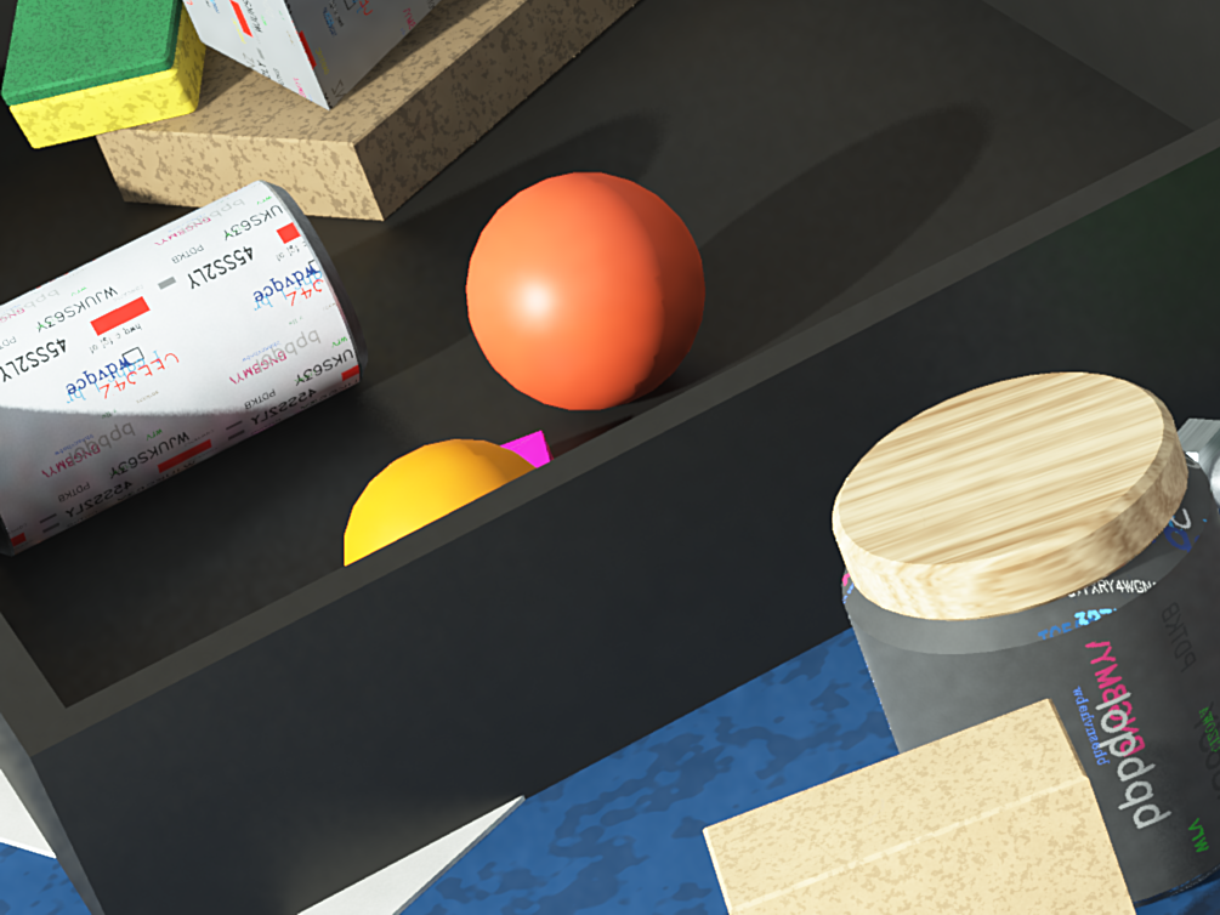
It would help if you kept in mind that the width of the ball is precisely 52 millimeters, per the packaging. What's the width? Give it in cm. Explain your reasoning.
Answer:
Real size ≈ 5.2 cm, as given
No estimate is needed, so the answer is 5.2 cm.
